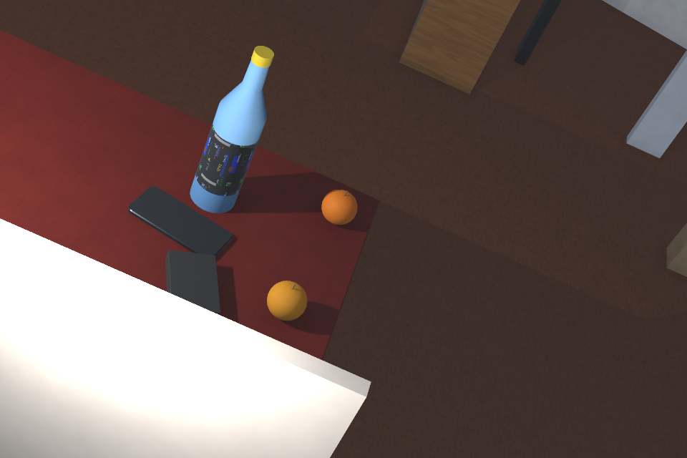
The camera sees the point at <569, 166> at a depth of 350 cm.
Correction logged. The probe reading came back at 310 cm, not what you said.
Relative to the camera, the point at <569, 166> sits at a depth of 310 cm.
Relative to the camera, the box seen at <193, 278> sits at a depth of 136 cm.
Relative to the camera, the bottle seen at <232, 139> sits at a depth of 140 cm.
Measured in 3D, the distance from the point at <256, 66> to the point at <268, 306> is 32 cm.
